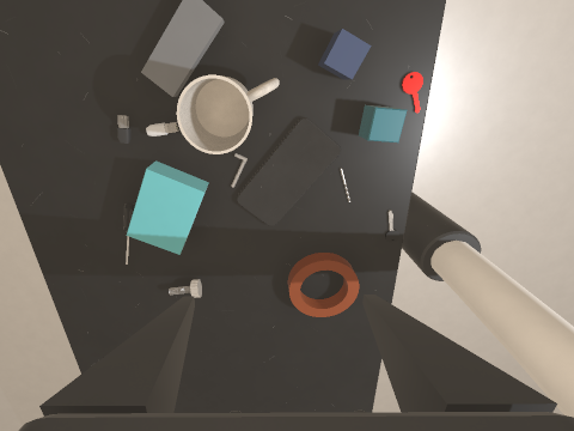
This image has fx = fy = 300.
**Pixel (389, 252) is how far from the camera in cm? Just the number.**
50.3

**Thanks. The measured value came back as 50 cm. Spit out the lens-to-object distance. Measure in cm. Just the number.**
50

